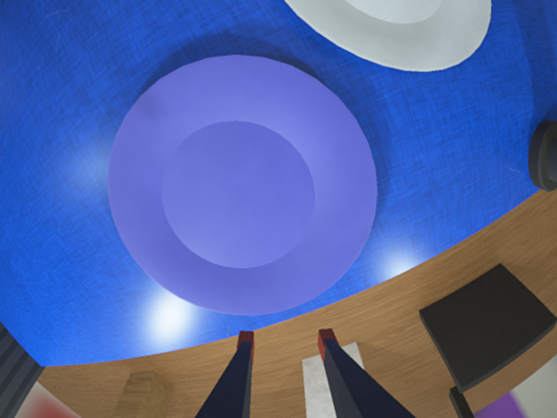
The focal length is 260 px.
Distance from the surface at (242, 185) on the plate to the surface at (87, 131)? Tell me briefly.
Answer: My estimate is 16.5 cm.
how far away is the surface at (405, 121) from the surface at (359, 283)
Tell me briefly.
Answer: I get 16.7 cm.
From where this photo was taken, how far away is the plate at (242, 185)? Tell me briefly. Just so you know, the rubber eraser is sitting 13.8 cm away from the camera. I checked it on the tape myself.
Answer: Roughly 21.6 cm from the viewpoint.
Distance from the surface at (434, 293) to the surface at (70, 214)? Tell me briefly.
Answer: I get 149.1 cm.
